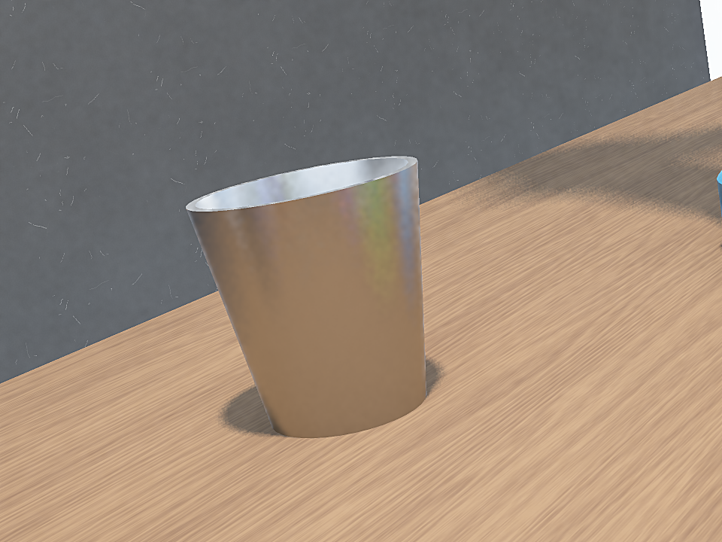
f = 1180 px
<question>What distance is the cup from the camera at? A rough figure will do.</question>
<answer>Estimated at 35 centimeters.</answer>
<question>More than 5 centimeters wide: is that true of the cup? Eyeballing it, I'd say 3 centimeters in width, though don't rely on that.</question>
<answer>yes</answer>
